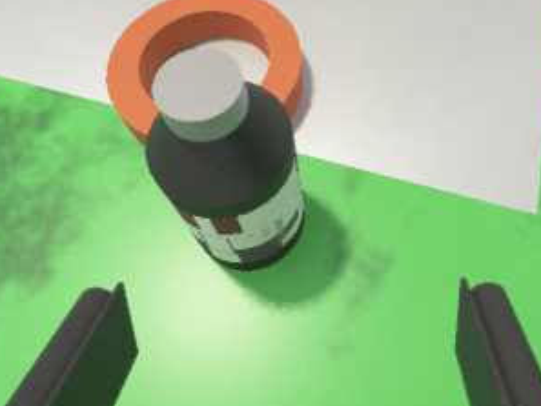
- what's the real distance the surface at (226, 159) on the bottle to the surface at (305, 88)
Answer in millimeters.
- approximately 142 millimeters
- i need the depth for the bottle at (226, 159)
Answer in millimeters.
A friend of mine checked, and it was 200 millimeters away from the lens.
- 200 millimeters
